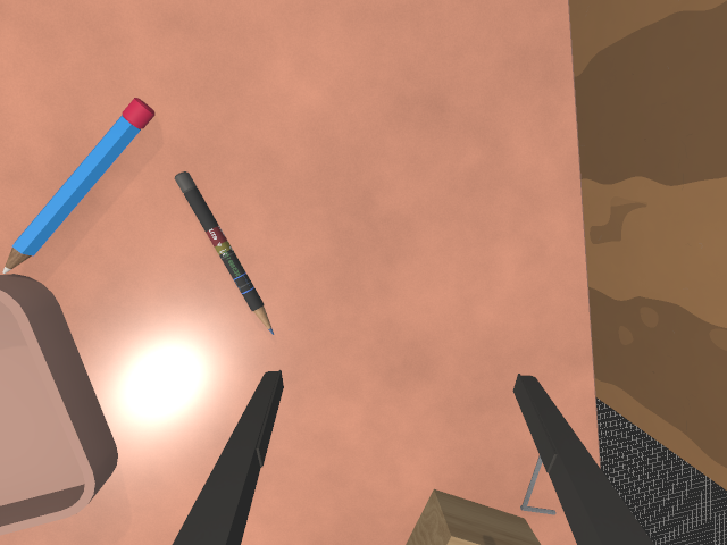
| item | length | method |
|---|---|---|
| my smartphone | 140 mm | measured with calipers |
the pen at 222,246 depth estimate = 193 mm
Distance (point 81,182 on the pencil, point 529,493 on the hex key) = 315 mm
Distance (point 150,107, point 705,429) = 734 mm
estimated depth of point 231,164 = 193 mm
